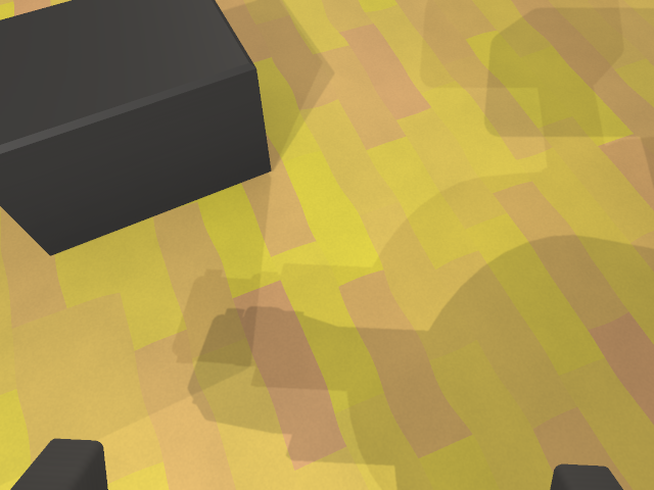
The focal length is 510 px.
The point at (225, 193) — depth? 177 millimeters
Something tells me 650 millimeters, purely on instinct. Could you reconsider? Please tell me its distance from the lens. 177 millimeters
